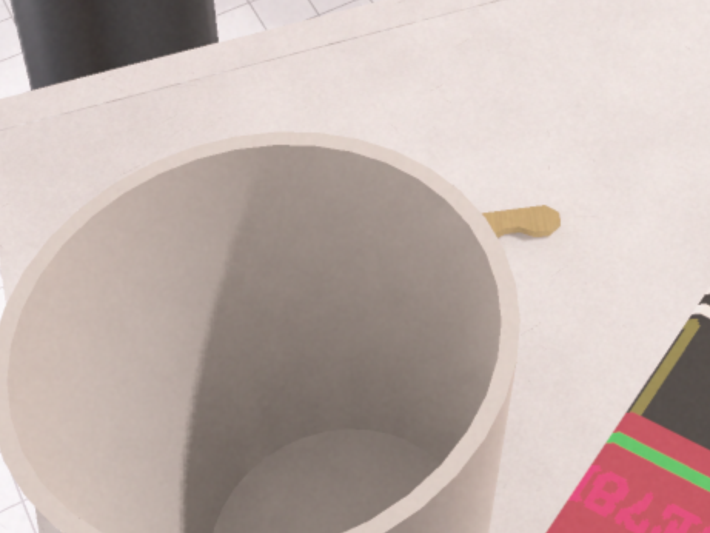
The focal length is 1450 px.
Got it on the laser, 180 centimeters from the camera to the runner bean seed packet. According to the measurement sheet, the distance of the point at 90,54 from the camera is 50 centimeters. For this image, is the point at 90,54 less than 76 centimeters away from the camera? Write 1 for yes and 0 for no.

1

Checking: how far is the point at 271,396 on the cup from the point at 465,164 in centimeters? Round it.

8 centimeters

